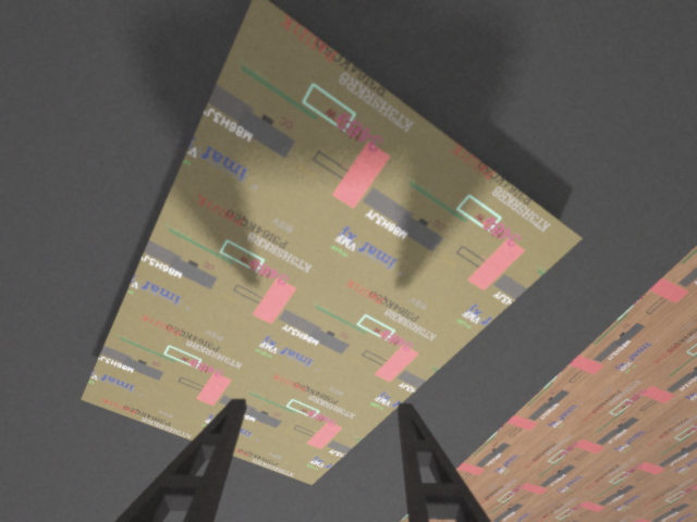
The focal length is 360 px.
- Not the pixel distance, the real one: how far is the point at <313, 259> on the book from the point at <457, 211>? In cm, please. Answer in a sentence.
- That's roughly 5.9 cm.
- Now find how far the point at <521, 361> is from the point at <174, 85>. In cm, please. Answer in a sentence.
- The distance is about 21 cm.
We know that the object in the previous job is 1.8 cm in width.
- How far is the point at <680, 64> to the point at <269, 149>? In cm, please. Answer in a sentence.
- I'd say 14.8 cm.
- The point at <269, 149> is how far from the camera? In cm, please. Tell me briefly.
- 12.4 cm from the camera.
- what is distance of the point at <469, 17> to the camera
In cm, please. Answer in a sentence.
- I'd say 12 cm.
